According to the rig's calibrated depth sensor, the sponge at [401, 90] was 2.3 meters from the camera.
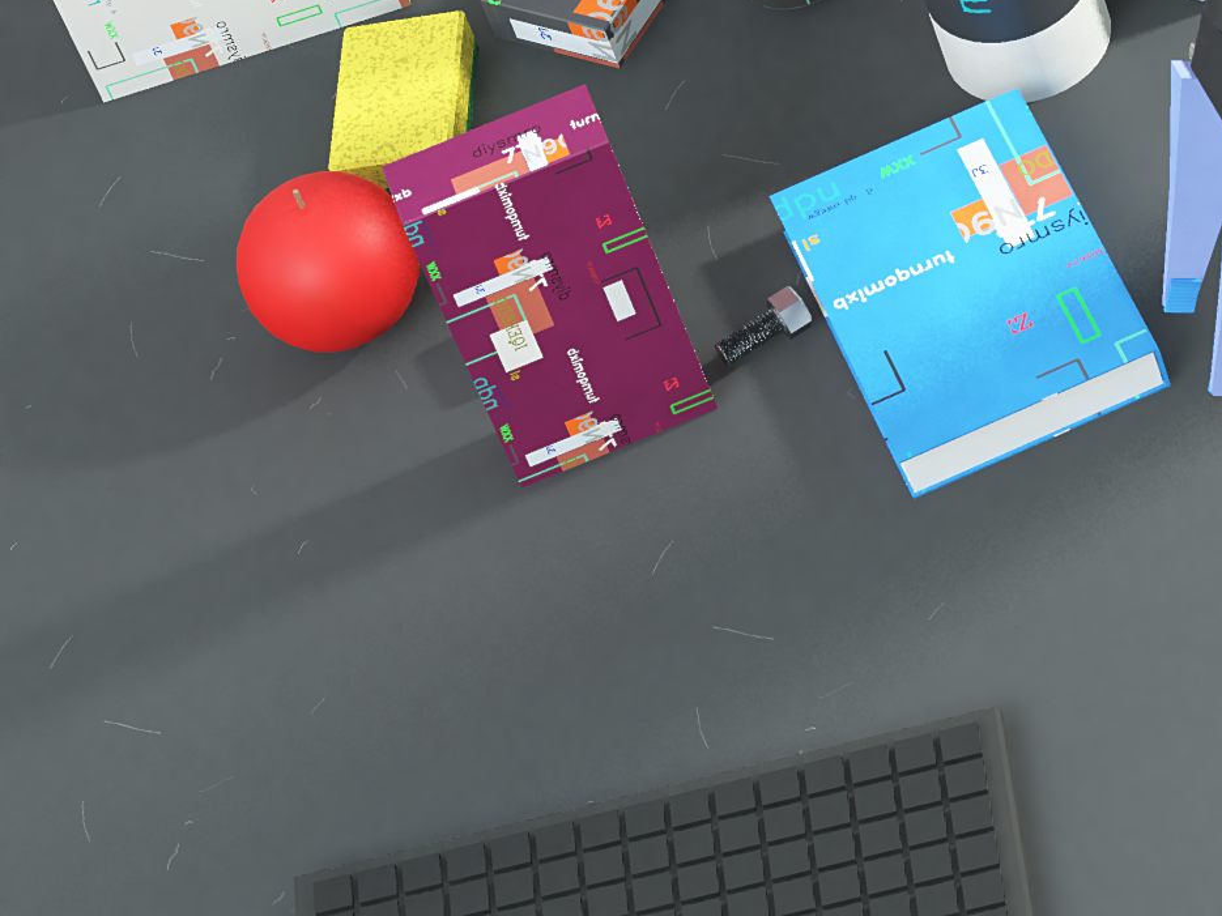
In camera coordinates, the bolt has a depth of 2.2 meters.
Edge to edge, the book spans 0.1 meters.
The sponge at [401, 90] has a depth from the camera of 2.3 meters.
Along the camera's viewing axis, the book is 2.2 meters out.
